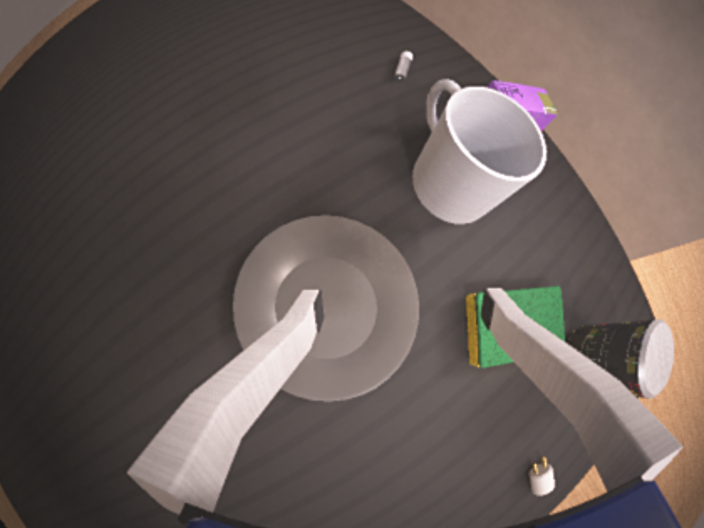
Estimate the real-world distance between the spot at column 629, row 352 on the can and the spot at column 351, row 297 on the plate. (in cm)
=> ~25.2 cm
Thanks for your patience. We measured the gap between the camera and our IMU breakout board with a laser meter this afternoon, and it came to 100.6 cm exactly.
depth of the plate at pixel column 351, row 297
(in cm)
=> ~24.5 cm
